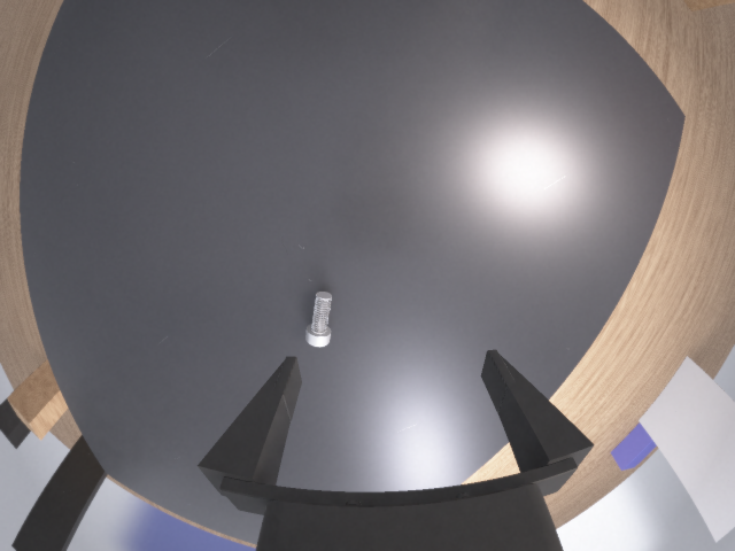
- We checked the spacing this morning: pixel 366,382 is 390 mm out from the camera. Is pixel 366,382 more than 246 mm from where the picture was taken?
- Yes.
